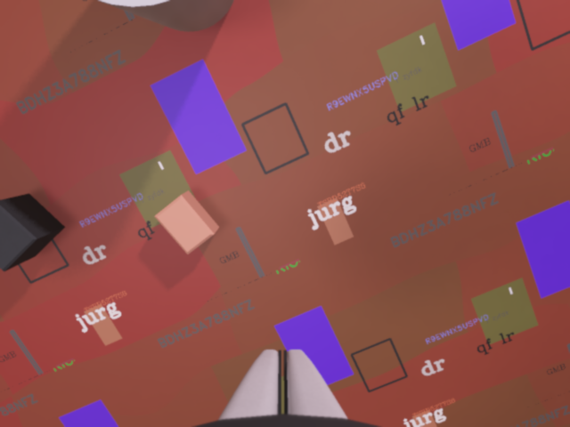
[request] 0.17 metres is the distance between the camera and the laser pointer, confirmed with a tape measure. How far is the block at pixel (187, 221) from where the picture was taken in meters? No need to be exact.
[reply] 0.2
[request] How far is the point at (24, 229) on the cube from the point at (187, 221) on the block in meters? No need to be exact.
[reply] 0.08
